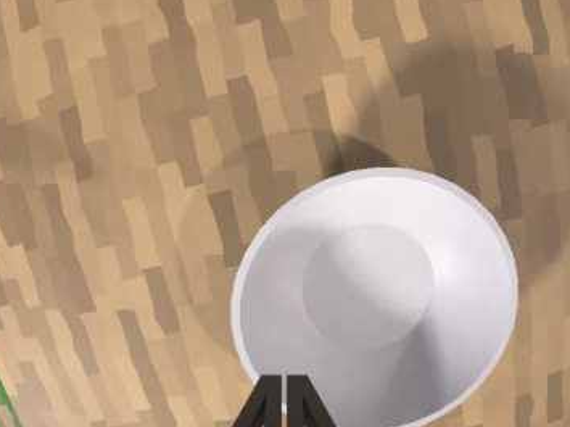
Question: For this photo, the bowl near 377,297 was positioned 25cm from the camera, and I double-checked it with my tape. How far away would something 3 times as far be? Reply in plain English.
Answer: Going by the figure you gave, it's 75cm.

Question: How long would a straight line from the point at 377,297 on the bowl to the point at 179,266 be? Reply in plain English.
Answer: 10.3cm

